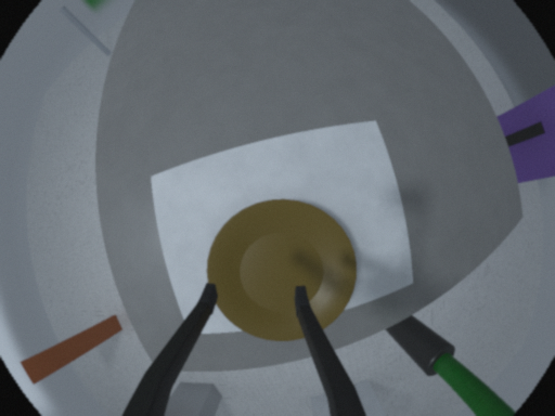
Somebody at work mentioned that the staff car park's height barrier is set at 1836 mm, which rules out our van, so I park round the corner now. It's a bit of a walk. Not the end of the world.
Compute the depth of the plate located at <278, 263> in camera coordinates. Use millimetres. 265 mm.
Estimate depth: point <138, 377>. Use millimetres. 1170 mm.
